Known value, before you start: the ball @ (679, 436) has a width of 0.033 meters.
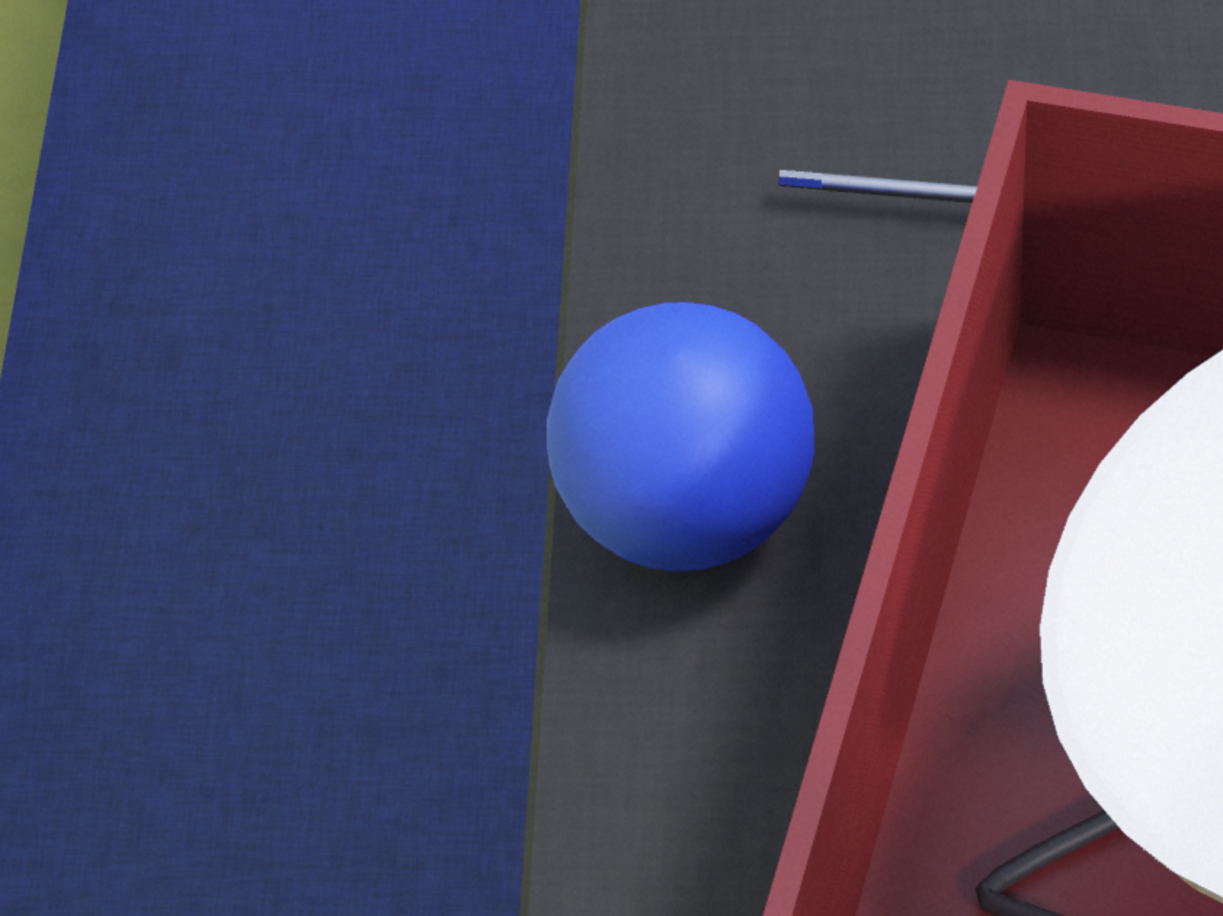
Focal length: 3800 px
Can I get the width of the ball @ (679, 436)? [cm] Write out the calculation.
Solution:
True size ~ 3.3 cm (your figure)
So the width is 3.3 cm.
